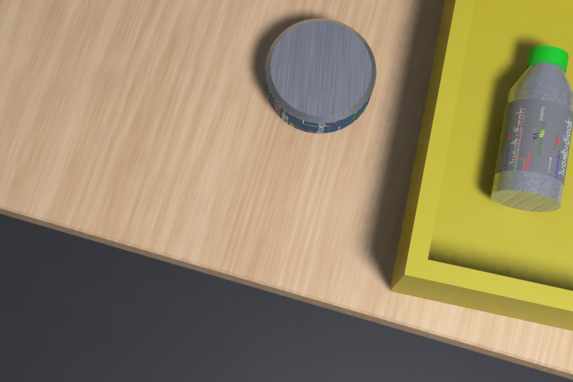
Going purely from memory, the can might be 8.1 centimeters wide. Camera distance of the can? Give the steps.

Real span ≈ 8.4 cm
Endpoints: (265, 76), (375, 76)
Span in pixels = 375 − 265 = 110 px
Focal length ≈ 990 px
Depth = focal length × real span ÷ span in pixels = 990 × 8.4 ÷ 110 = 75.6 cm
